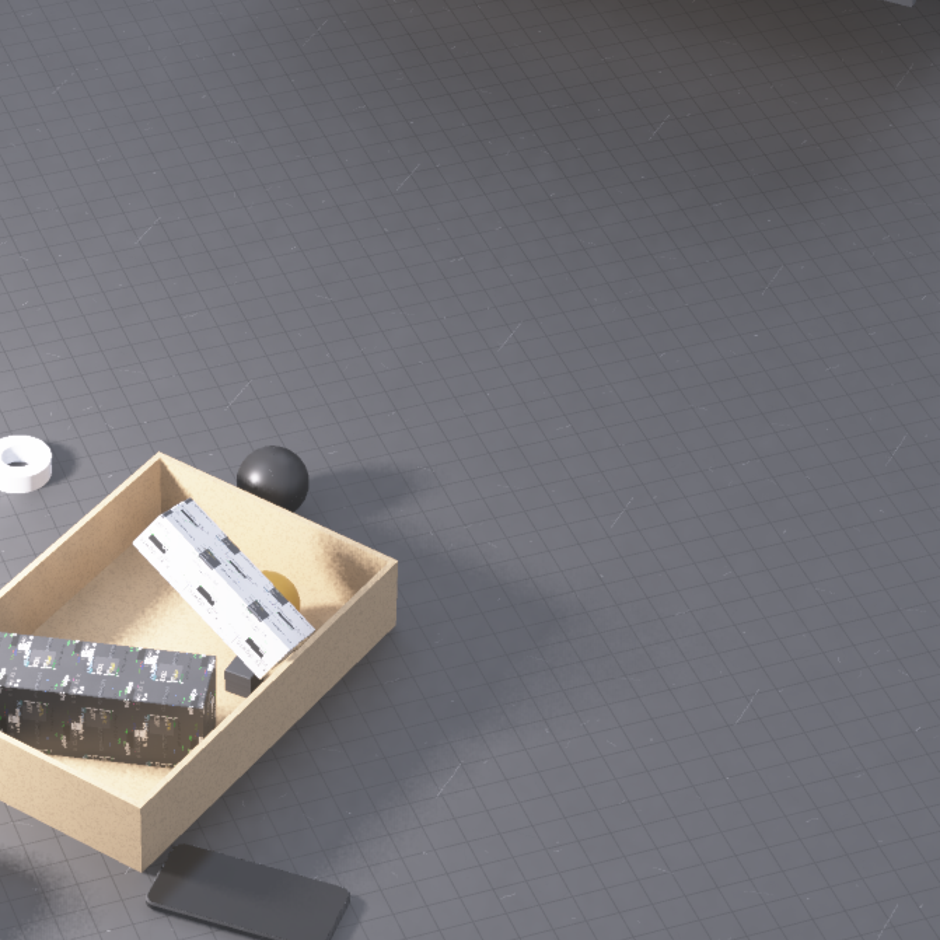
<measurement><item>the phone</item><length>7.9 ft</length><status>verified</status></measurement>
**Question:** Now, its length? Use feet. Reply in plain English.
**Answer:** It looks closer to 0.5 ft, so I'd double-check that 7.9 ft.

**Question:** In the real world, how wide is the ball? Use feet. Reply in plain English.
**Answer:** Around 0.2 ft across.

